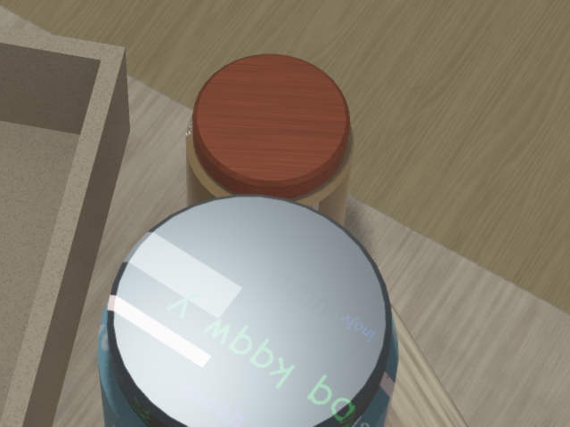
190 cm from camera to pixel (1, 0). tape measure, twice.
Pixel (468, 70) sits 188 cm from the camera.
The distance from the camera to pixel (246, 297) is 55 cm.
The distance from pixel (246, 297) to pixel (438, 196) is 127 cm.
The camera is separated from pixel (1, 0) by 190 cm.
